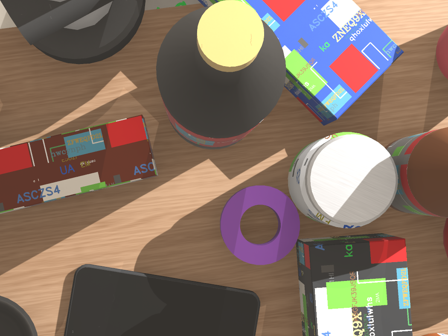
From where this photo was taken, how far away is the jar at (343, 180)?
roughly 57.6 centimetres
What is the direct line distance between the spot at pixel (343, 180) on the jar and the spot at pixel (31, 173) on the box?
roughly 23.4 centimetres
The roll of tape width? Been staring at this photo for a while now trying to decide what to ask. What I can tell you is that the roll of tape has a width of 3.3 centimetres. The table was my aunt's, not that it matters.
3.3 centimetres
